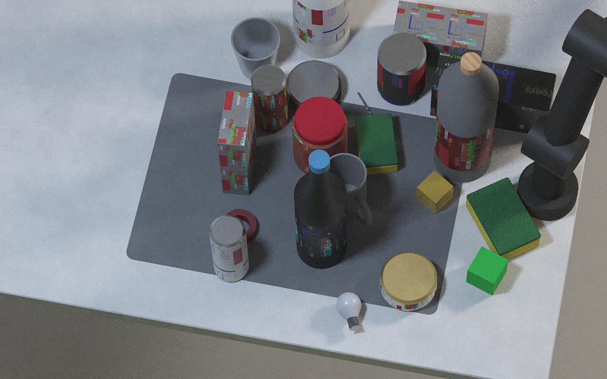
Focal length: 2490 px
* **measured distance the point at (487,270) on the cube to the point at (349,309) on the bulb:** 0.21 metres
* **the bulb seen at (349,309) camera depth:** 3.69 metres
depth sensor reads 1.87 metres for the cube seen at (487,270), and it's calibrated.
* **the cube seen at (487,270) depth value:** 1.87 metres
